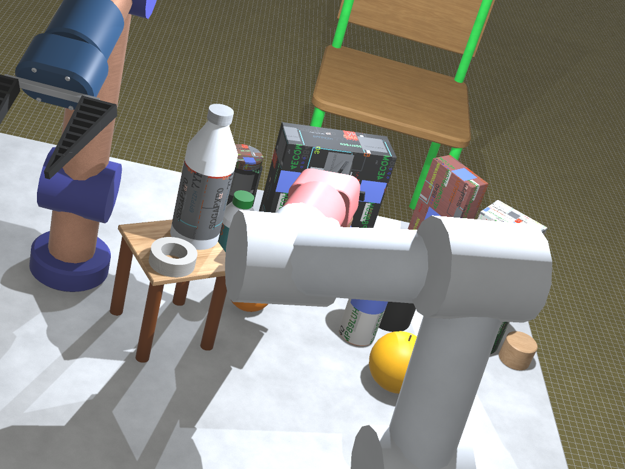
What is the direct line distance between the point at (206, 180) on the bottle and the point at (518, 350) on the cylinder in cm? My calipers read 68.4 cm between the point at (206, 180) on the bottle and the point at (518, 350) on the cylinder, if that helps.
68.4 cm, as you mentioned.
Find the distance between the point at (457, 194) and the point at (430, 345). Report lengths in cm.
I get 74.1 cm.
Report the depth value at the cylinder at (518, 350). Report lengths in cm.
The depth is 178.9 cm.
